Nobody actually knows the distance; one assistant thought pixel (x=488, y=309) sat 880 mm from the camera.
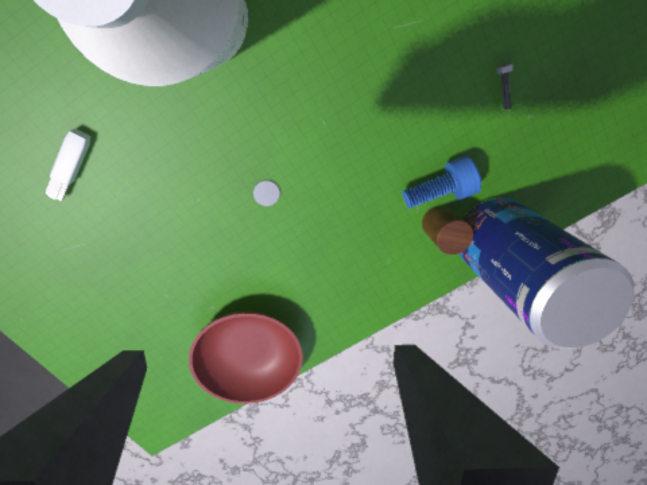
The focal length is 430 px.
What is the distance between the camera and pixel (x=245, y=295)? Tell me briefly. Maybe 375 mm.
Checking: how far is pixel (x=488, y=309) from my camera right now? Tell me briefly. About 1350 mm.
